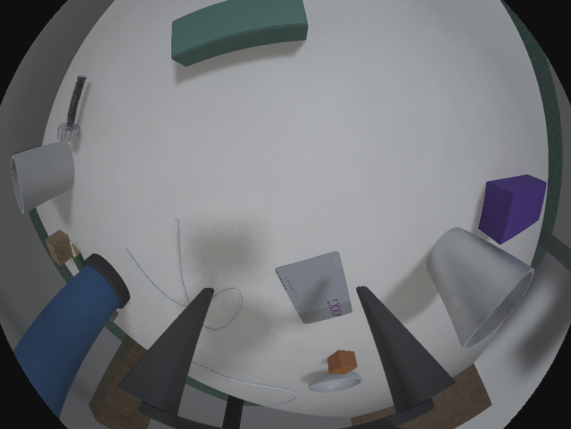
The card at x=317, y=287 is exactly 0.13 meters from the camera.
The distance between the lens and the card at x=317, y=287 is 0.13 meters.
